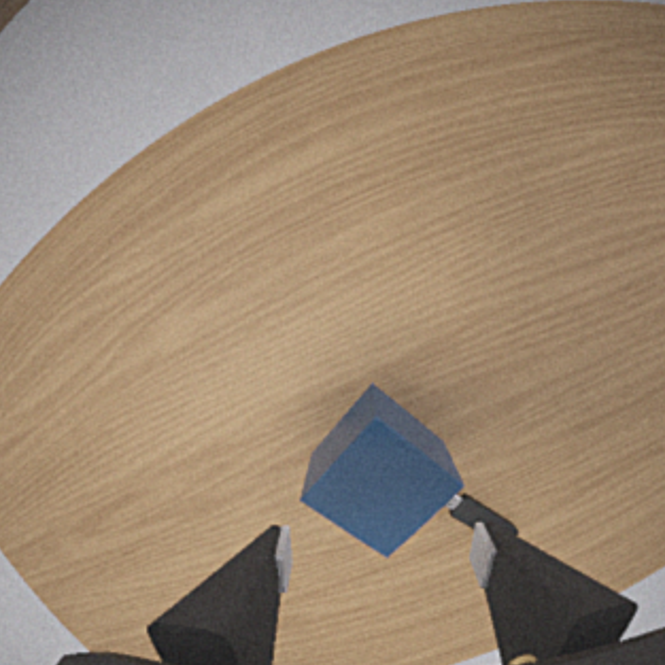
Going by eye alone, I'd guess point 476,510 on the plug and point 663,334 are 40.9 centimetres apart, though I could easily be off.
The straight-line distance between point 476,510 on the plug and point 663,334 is 14 centimetres.
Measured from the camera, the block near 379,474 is 13.2 centimetres away.
